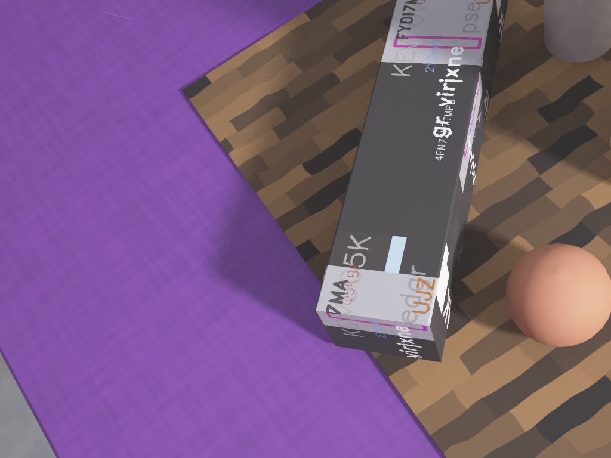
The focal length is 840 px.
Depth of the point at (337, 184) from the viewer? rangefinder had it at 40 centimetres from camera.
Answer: 40 centimetres
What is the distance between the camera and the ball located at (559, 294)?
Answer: roughly 30.6 centimetres
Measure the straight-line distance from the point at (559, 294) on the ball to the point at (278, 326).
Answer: roughly 12.5 centimetres
